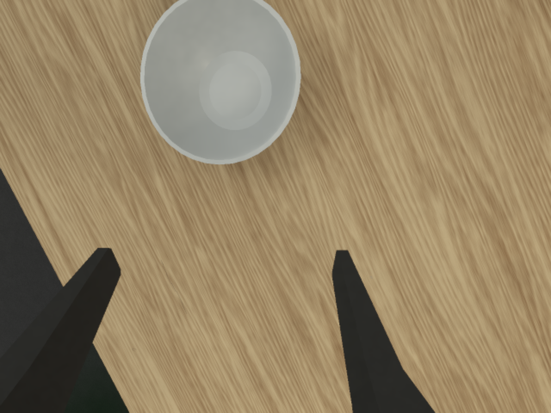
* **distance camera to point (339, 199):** 9.9 in.
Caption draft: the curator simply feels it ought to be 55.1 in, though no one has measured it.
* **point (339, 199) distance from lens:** 9.9 in.
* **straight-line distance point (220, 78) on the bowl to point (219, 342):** 9.2 in.
